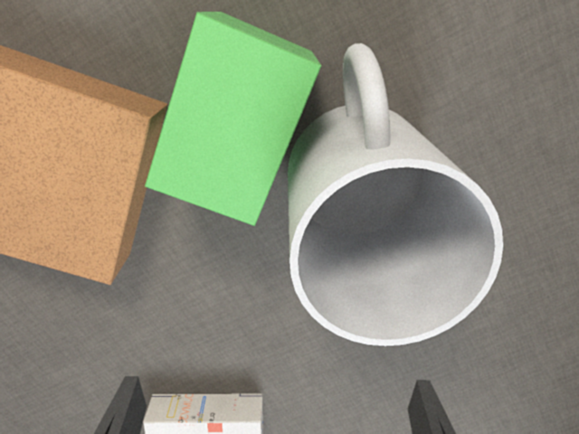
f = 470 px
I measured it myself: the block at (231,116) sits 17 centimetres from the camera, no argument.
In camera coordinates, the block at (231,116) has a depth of 17 centimetres.
